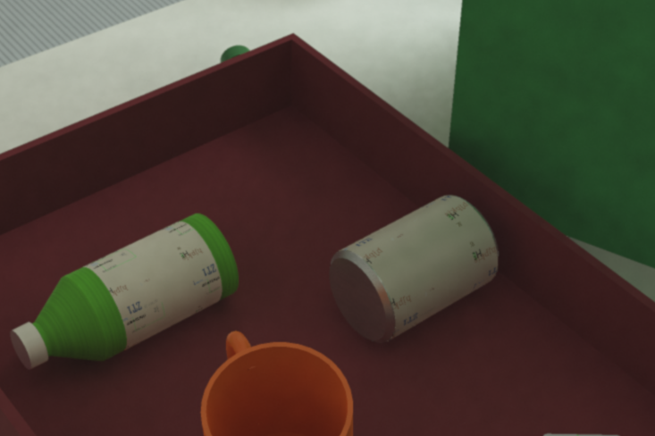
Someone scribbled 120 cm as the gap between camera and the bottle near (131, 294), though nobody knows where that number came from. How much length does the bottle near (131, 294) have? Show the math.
Depth ≈ 92.1 cm
Opposite edges: (16, 352), (228, 246)
Apparent size = √((228 - 16)² + (352 - 246)²) = 237 px
Focal length ≈ 1300 px
Physical size = depth × apparent size / focal length = 92.1 × 237 / 1300 = 16.8 cm
